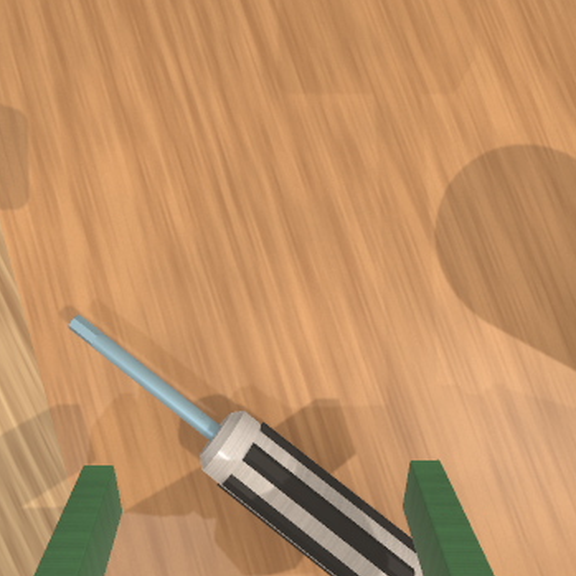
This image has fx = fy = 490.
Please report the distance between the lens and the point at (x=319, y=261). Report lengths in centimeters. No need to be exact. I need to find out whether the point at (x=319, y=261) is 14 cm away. 18 cm
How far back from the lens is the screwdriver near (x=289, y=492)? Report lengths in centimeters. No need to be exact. 15 cm
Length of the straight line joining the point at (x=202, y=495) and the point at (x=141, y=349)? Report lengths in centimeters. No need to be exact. 5 cm
